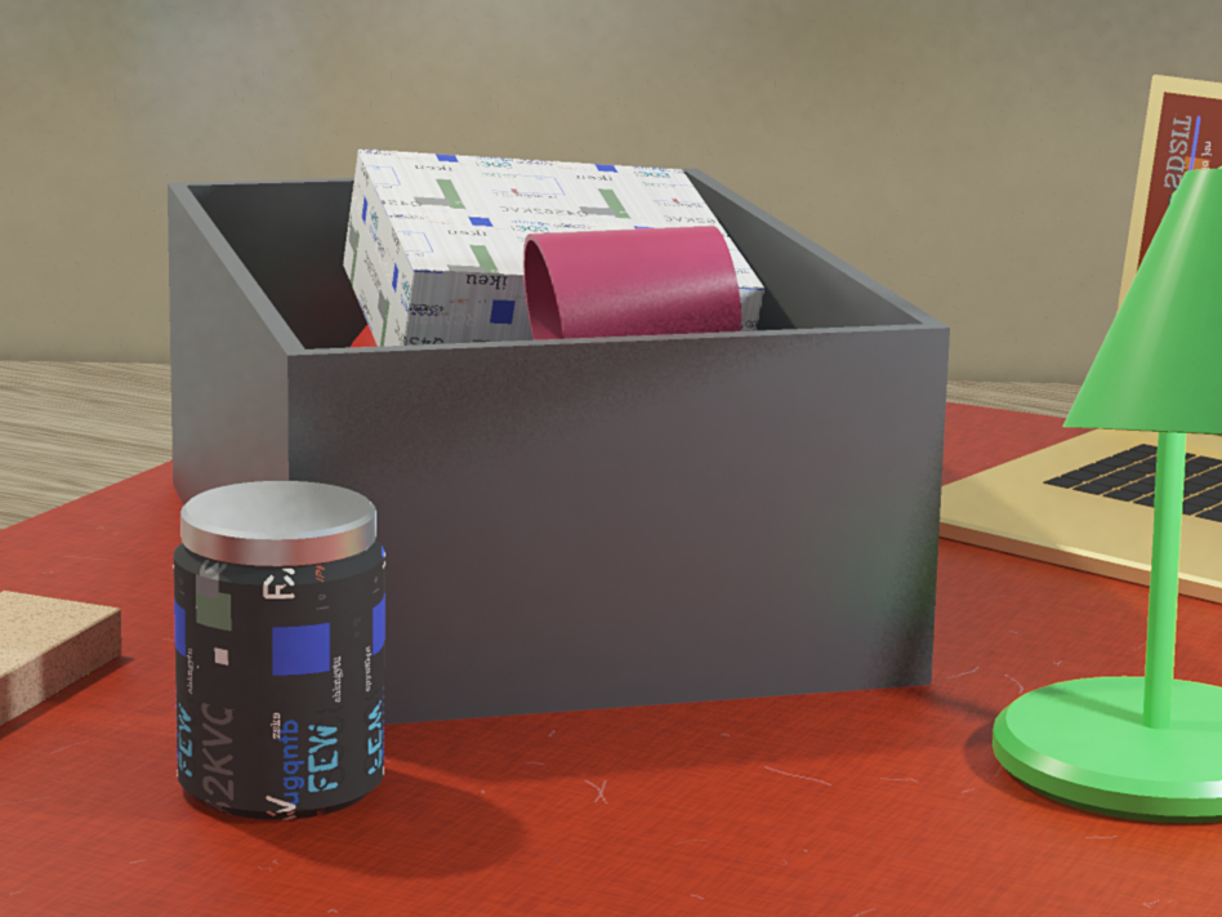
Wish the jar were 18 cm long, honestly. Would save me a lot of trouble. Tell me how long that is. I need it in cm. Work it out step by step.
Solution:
Distance ≈ 128.7 cm
Endpoints: (278, 481), (278, 819)
Apparent span = 819 − 481 = 338 px
Focal length ≈ 3140 px
True span = distance × apparent span / focal length = 128.7 × 338 / 3140 = 13.9 cm
